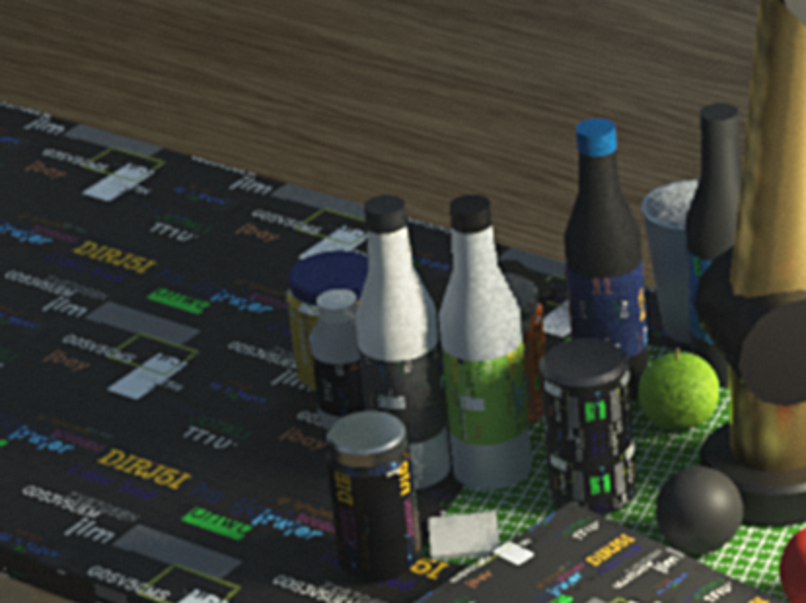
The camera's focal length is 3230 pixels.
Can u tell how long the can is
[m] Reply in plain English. 0.13 m, roughly.
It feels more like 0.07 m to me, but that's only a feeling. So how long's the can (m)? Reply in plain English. About 0.13 m.
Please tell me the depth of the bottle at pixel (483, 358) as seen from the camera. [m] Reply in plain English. The camera is 2.4 m from the bottle at pixel (483, 358).
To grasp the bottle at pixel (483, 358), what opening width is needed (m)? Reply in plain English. Probably around 0.06 m.
